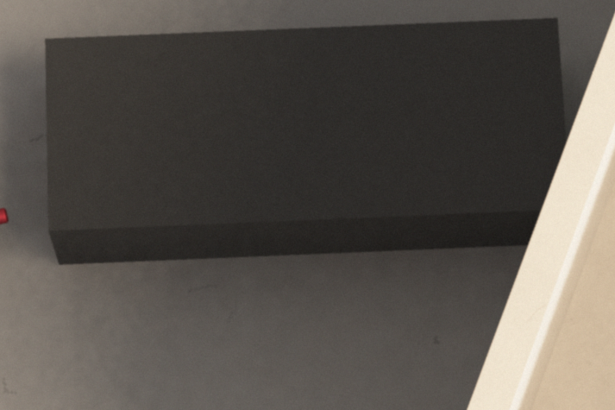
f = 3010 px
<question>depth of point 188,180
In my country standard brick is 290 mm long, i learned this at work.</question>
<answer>815 mm.</answer>
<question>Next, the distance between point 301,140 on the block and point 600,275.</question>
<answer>93 mm.</answer>
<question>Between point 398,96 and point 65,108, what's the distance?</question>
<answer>91 mm.</answer>
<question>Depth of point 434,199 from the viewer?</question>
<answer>813 mm.</answer>
